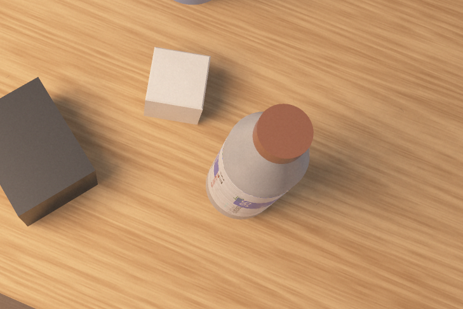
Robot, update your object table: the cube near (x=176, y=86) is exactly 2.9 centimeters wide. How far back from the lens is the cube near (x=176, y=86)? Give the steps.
Real span = 2.9 cm (given)
Opposite edges: (149, 81), (205, 90)
Apparent span = sqrt((205 - 149)^2 + (90 - 81)^2) = 57 px
Focal length ≈ 710 px
Depth = focal length * real span / apparent span = 710 * 2.9 / 57 = 36.1 cm
